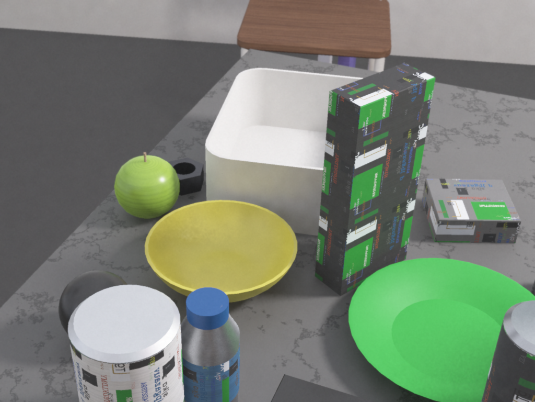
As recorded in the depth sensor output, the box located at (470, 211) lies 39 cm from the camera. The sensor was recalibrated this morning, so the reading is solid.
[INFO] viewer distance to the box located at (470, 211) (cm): 39
